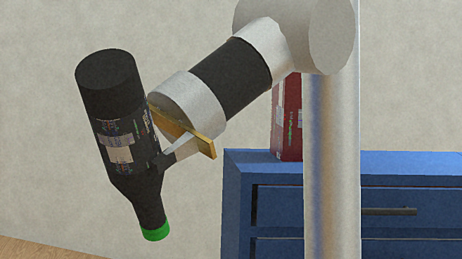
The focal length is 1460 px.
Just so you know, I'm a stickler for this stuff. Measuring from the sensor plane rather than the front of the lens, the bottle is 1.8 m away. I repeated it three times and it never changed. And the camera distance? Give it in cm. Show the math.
Depth = 180.0 cm, as given
There's nothing to calculate: the depth is 180.0 cm.
